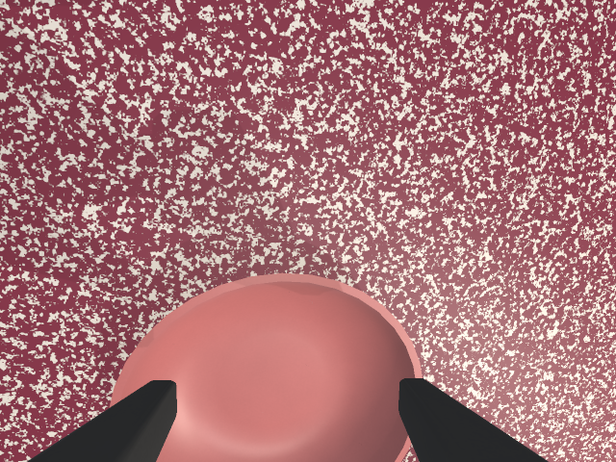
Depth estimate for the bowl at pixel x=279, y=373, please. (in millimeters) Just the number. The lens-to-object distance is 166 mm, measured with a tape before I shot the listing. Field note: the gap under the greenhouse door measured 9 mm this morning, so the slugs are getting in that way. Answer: 166
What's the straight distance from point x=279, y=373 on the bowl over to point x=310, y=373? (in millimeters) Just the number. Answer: 14
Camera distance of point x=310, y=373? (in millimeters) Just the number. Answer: 169
